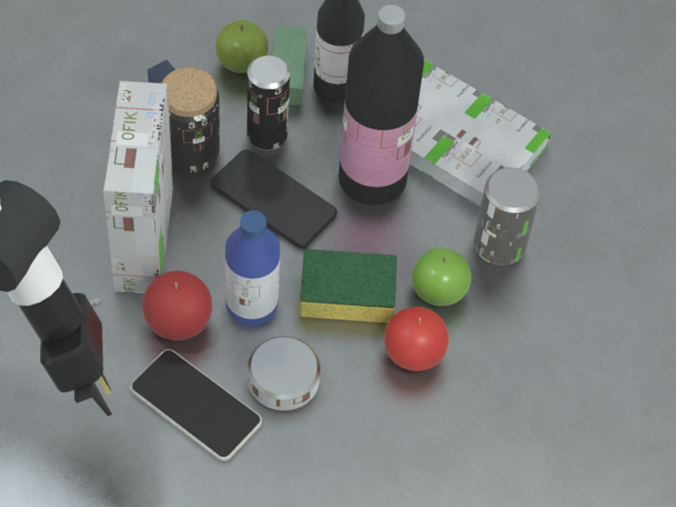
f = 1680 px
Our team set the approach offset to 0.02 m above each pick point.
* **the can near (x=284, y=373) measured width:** 0.08 m
